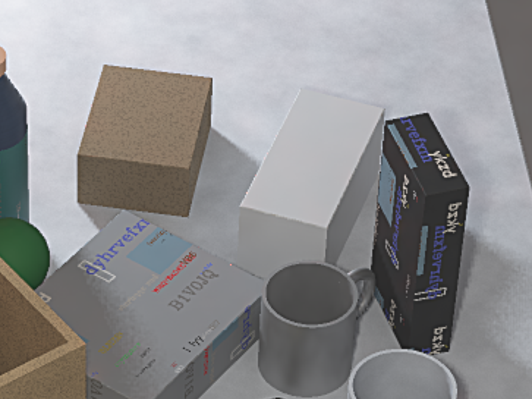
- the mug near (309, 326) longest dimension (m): 0.1
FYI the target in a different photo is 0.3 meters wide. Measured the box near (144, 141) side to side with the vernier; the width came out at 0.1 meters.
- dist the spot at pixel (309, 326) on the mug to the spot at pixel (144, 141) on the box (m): 0.3
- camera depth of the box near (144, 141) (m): 2.4
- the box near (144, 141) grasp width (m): 0.1
